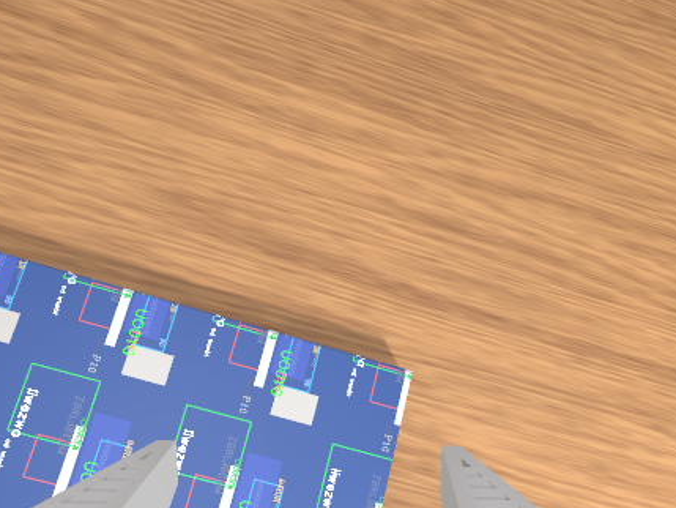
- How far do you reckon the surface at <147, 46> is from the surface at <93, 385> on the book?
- 7 in
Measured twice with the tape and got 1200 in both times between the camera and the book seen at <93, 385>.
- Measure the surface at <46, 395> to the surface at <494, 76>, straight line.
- 11.5 in
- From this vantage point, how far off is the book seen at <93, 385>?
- It looks closer to 14.3 in, so I'd double-check that 1200 in.
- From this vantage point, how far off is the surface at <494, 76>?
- 18.3 in
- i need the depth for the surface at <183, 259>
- 15.8 in
